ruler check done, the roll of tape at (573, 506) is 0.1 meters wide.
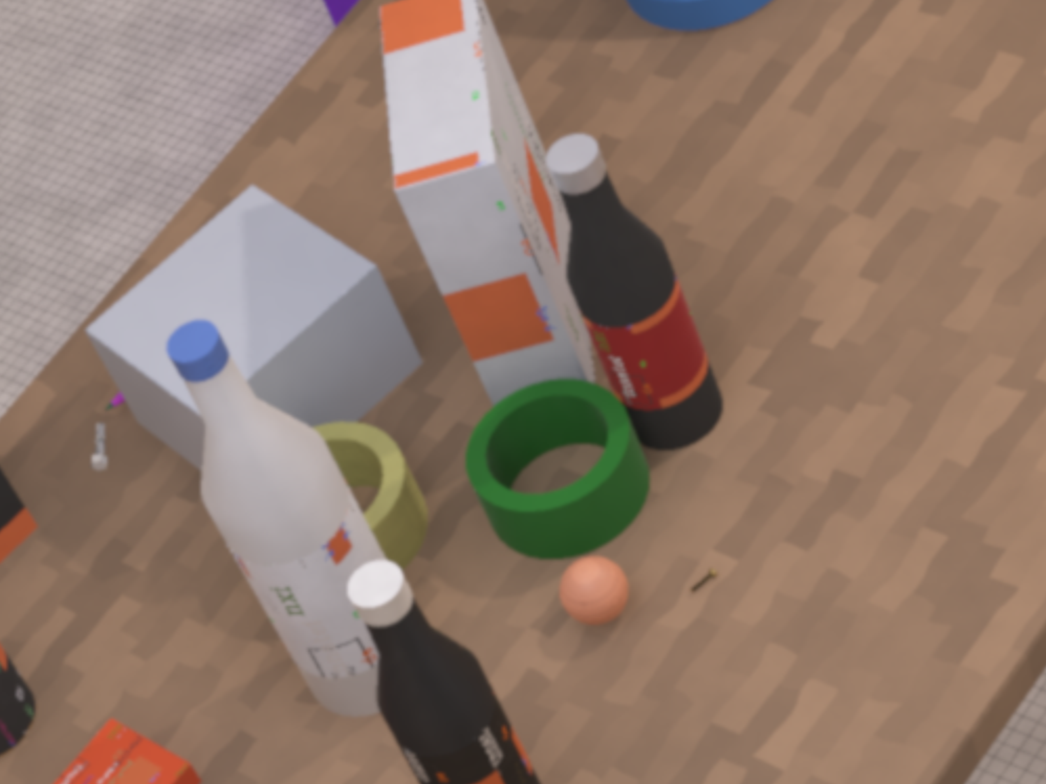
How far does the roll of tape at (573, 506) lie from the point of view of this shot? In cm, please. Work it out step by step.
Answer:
Real size = 10.0 cm (your figure)
Endpoints: (482, 507), (632, 432)
Apparent size = √((632 − 482)² + (507 − 432)²) = 168 px
Focal length ≈ 3380 px
Depth = focal length × real size ÷ apparent size = 3380 × 10.0 ÷ 168 = 201.2 cm
